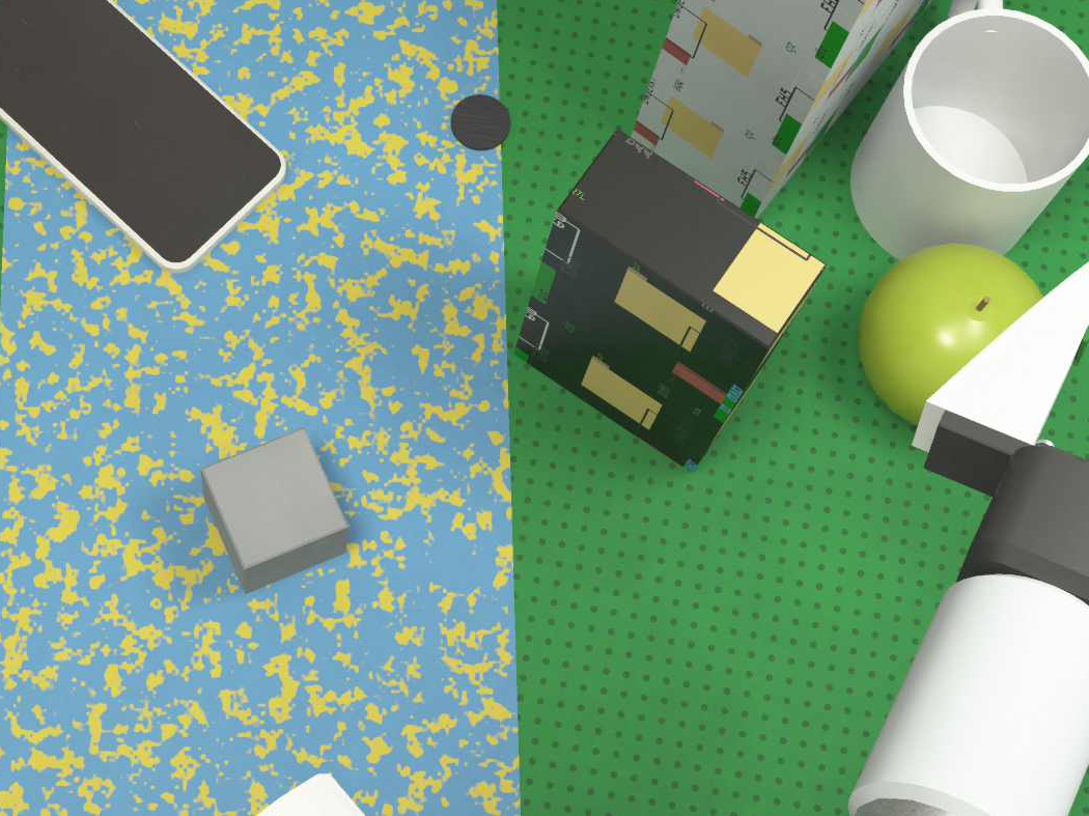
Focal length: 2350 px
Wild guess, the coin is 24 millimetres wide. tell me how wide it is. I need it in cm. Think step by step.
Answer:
Distance from the camera ≈ 99.6 cm
Edge pixels: (450, 122), (509, 122)
Size in pixels = 509 - 450 = 59 px
True size = distance from the camera · size in pixels / focal length = 99.6 · 59 / 2350 = 2.5 cm
